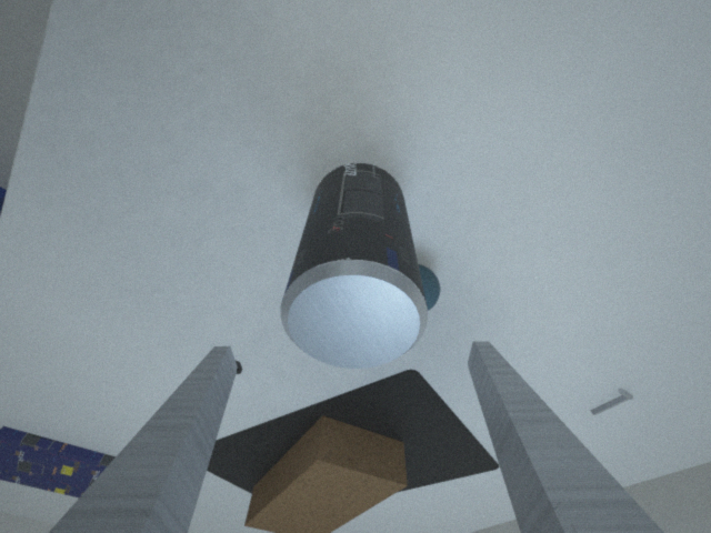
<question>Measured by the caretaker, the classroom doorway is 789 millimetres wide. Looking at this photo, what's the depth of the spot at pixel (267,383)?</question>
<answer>379 millimetres</answer>
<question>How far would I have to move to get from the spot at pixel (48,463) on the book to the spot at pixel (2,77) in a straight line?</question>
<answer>1020 millimetres</answer>
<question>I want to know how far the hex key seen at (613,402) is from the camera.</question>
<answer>376 millimetres</answer>
